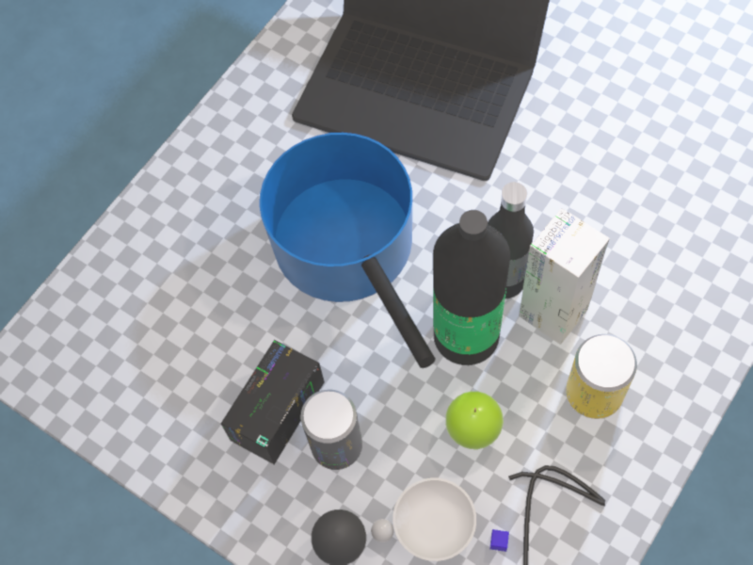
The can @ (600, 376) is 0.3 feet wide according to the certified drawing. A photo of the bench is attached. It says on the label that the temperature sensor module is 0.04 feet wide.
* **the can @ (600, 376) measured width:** 0.3 feet
